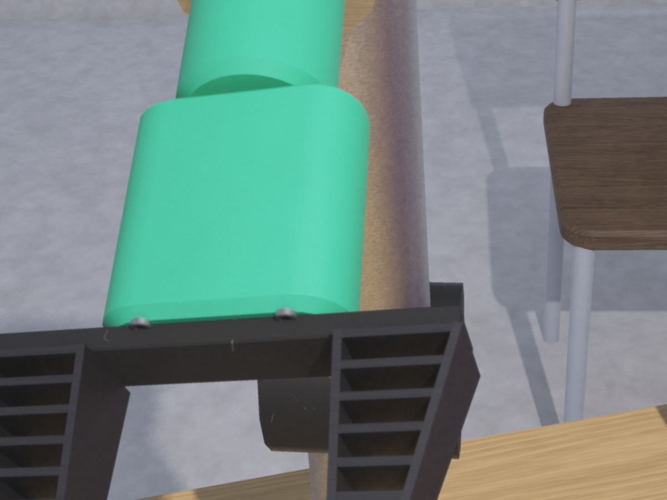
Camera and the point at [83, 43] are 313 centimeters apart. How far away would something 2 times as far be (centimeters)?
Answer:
626 cm
